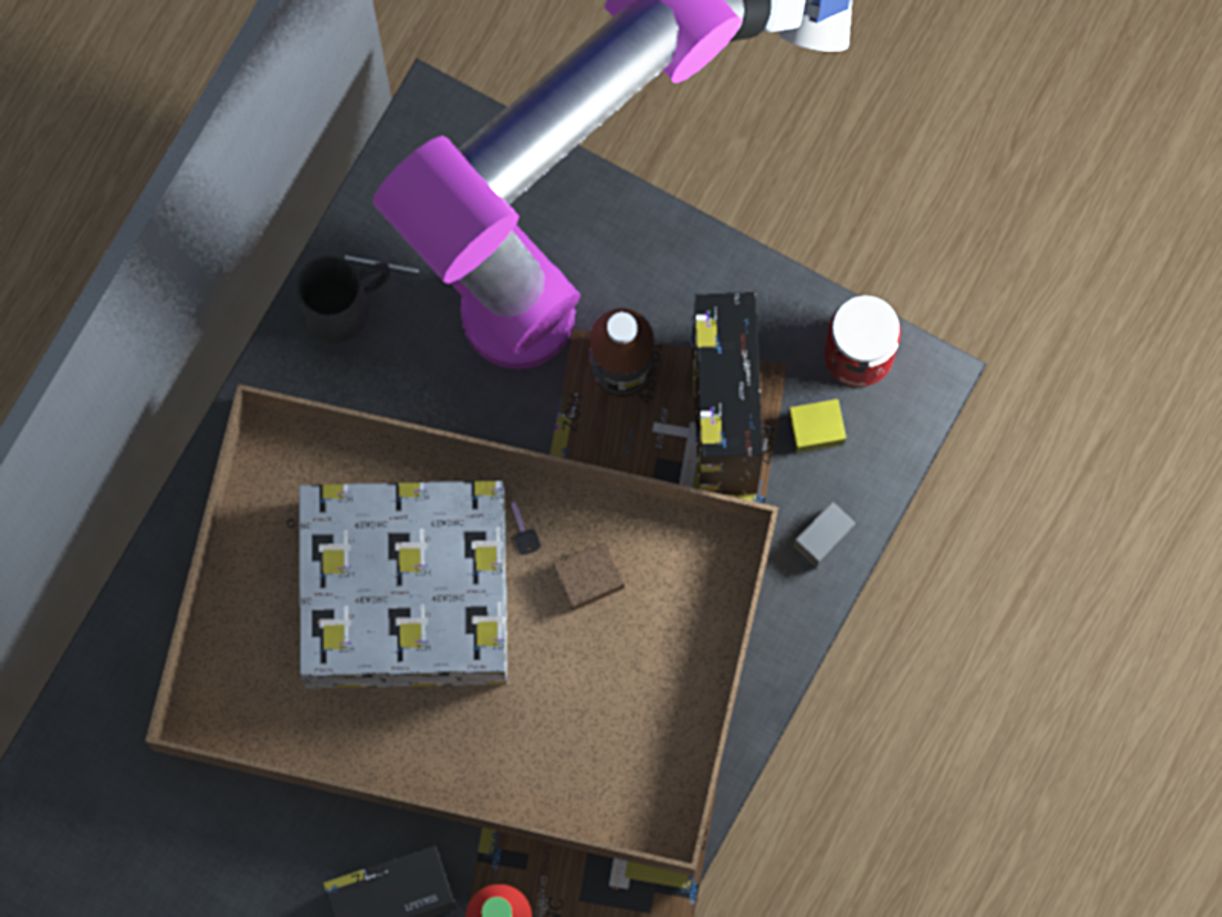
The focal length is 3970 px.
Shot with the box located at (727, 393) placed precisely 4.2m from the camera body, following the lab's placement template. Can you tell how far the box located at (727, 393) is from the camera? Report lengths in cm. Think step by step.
Depth: about 420.0 cm, as given
There's nothing to calculate: the depth is 420.0 cm.
